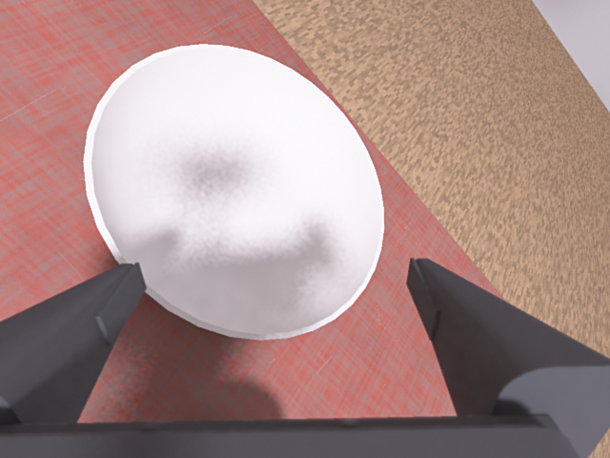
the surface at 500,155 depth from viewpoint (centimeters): 213.9
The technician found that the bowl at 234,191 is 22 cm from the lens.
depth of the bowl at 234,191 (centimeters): 22
